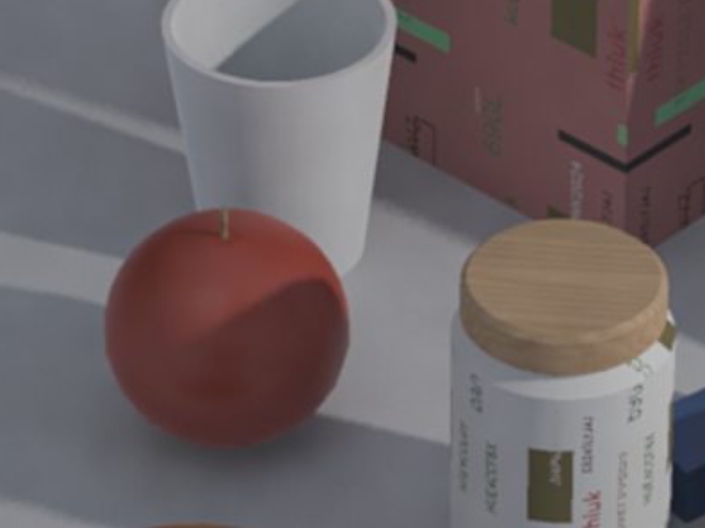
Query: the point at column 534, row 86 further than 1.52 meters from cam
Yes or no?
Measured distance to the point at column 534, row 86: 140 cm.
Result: No.
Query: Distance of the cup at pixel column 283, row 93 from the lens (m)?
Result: Around 1.35 meters.
